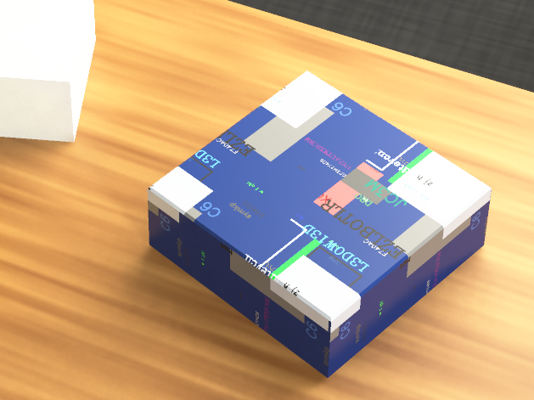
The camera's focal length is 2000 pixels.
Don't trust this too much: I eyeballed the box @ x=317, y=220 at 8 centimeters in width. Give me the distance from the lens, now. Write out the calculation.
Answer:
True size ≈ 8.2 cm
Edge pixels: (215, 138), (424, 294)
Apparent size = √((424 − 215)² + (294 − 138)²) = 261 px
Depth = focal length × true size / apparent size = 2000 × 8.2 / 261 = 62.8 cm
